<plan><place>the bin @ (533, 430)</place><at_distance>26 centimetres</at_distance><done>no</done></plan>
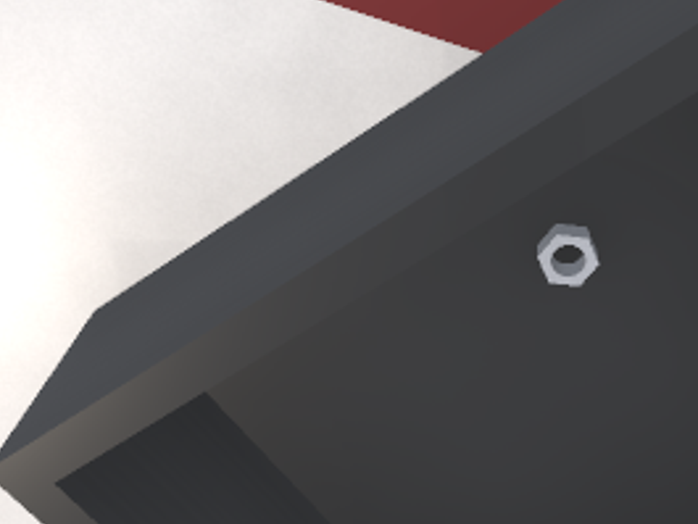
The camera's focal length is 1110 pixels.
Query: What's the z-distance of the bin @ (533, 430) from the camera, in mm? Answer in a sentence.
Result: In camera coordinates, the bin @ (533, 430) has a depth of 220mm.
